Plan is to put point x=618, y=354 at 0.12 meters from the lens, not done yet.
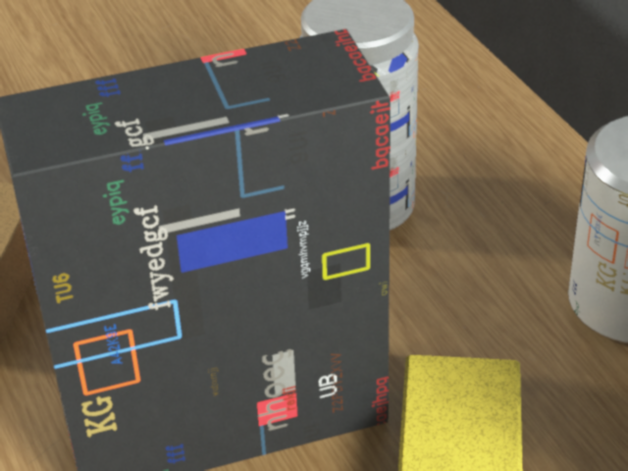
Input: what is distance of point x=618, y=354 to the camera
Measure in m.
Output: 0.75 meters.
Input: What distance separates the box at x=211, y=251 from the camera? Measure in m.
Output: 0.605 meters.
